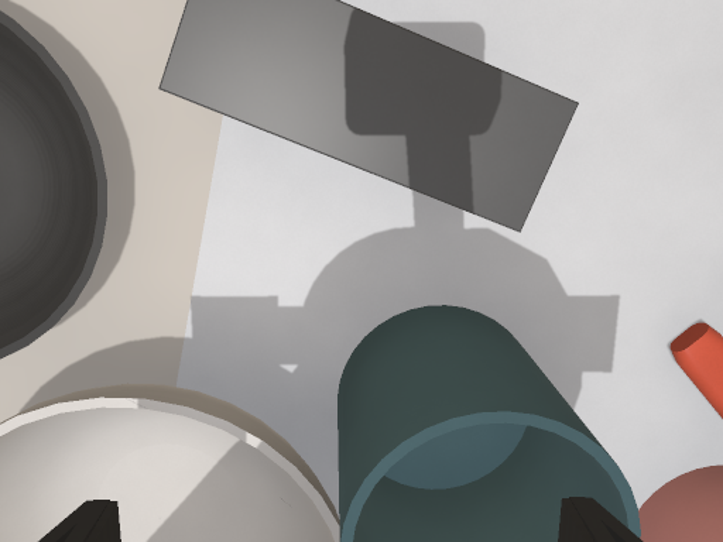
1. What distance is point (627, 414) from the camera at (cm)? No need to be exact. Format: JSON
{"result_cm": 26}
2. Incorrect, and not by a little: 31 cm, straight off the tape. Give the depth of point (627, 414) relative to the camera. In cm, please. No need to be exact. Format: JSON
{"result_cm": 31}
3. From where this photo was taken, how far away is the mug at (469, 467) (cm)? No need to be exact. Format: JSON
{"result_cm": 31}
